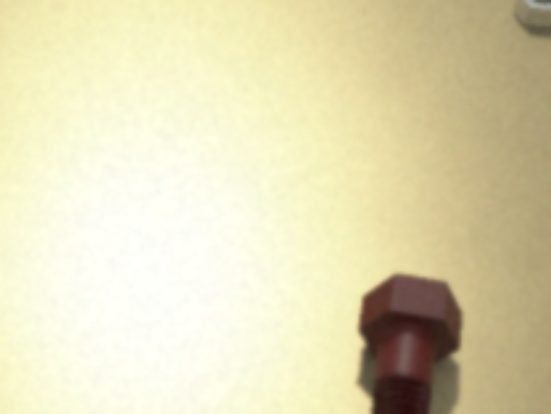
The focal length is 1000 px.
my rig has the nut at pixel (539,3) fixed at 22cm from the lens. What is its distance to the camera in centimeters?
The stated value is 22cm.

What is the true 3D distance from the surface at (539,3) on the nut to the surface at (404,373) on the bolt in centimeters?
Straight line: 10.4cm.

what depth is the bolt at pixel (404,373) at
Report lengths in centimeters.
It's 14.7cm away.

